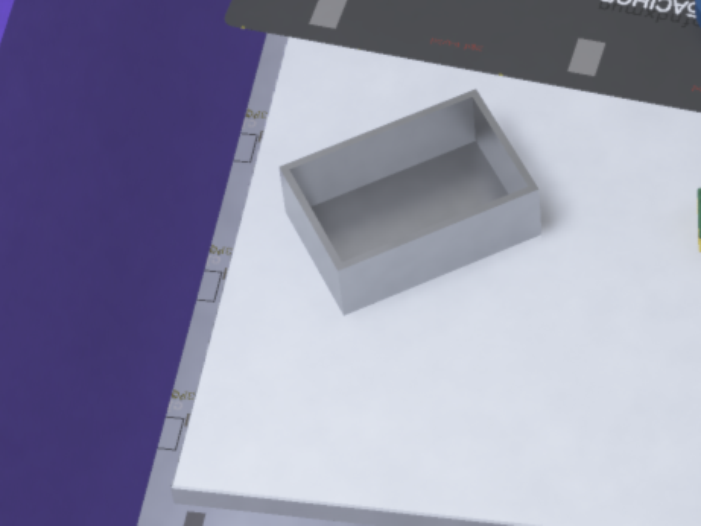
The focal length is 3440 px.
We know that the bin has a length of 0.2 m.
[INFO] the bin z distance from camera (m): 3
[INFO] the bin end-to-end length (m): 0.2
